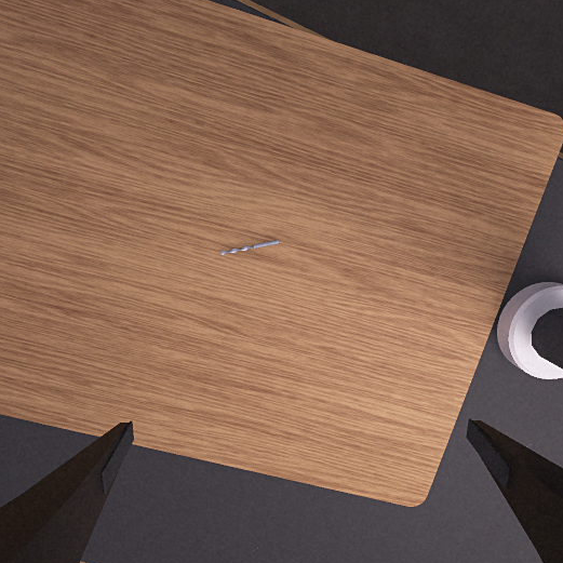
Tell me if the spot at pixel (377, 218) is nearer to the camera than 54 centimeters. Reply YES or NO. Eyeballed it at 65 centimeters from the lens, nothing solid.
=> YES
